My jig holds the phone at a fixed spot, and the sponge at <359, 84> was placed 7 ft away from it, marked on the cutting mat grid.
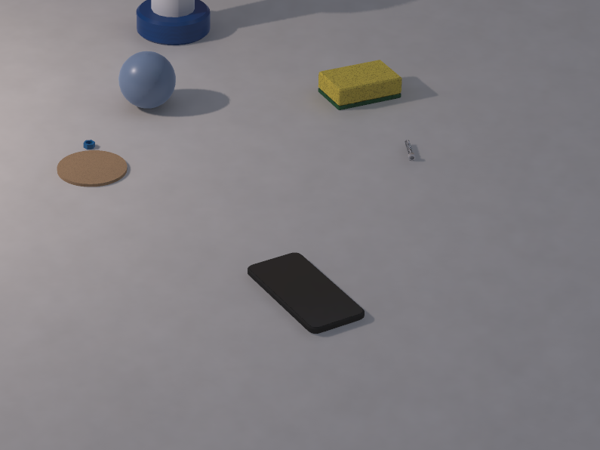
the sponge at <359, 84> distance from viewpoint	7 ft
